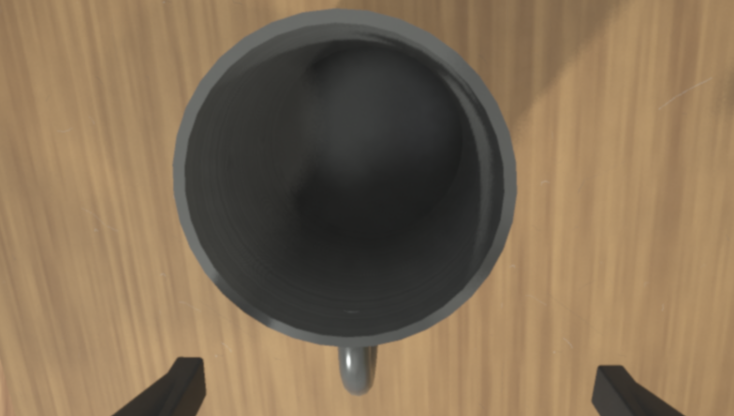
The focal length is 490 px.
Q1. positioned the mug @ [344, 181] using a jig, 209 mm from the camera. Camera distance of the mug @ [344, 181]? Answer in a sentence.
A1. The depth of the mug @ [344, 181] is 209 mm.

